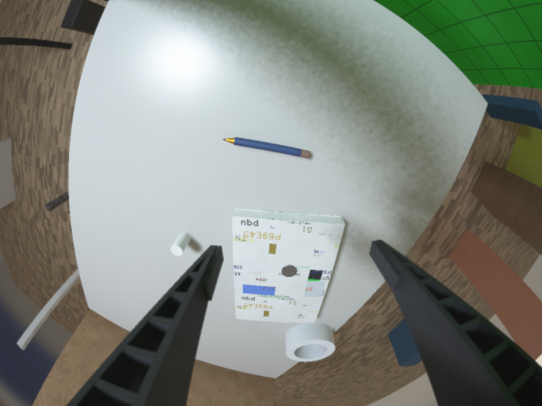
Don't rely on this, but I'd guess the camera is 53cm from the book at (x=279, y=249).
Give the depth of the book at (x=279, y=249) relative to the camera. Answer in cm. About 31.9 centimeters
